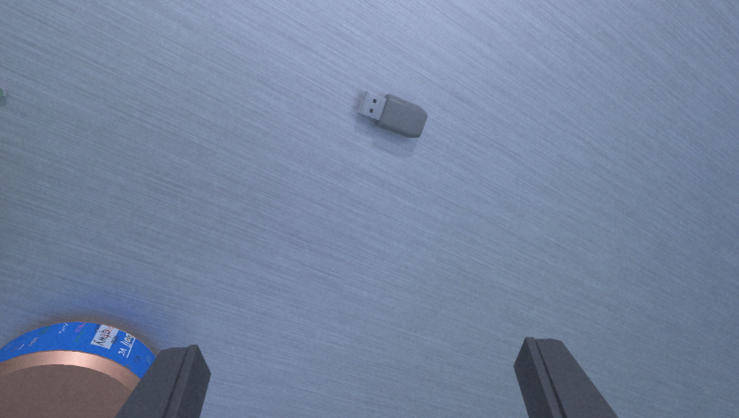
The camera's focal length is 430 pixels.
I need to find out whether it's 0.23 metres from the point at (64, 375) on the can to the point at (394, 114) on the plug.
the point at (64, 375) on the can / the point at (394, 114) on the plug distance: 0.2 metres
